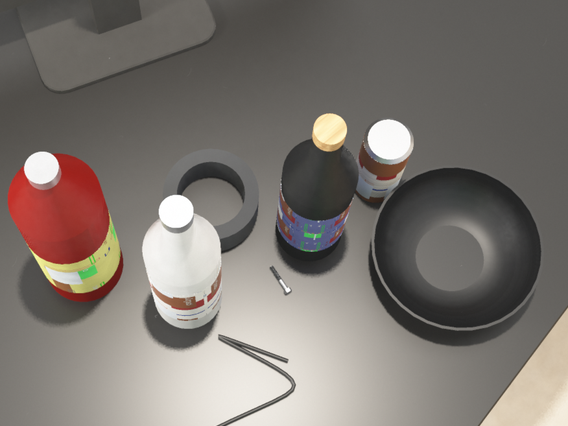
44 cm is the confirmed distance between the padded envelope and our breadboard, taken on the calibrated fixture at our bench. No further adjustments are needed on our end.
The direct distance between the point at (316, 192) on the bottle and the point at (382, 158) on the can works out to 12 cm.
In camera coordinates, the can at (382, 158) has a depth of 120 cm.
